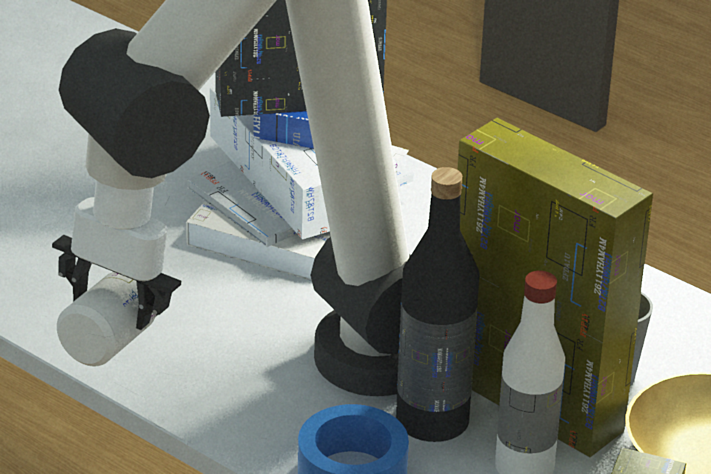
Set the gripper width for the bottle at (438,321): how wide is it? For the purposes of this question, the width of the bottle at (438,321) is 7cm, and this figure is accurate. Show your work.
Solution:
Real size ≈ 7.0 cm (given)
Answer: 7.0 cm
